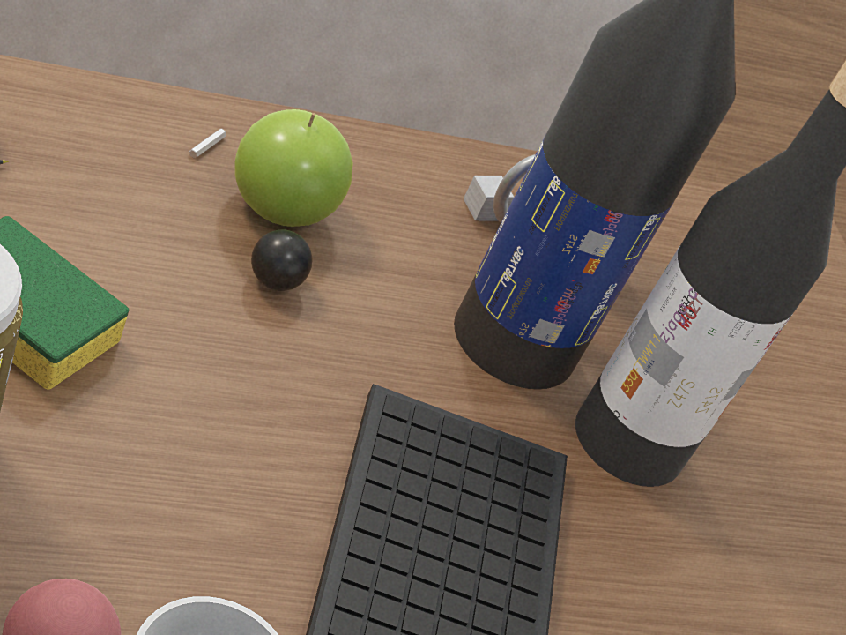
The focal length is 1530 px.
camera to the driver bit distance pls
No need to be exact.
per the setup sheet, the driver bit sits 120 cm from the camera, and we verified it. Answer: 120 cm
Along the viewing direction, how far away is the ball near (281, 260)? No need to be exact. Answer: 108 cm
